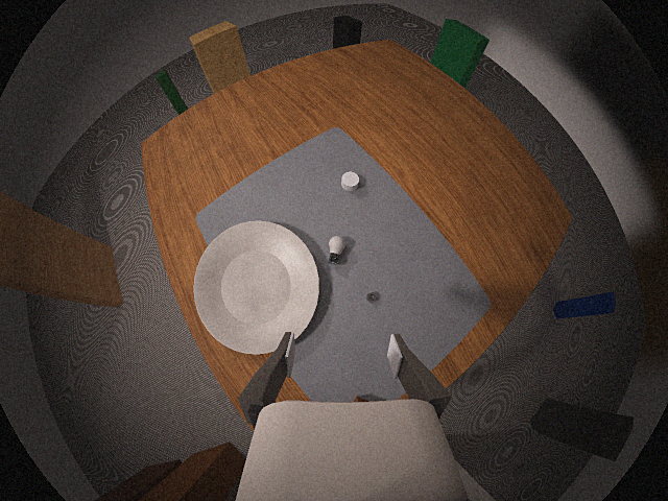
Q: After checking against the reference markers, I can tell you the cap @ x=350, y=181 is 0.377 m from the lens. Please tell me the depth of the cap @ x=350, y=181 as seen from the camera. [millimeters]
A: 377
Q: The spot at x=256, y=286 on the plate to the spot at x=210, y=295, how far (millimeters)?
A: 81
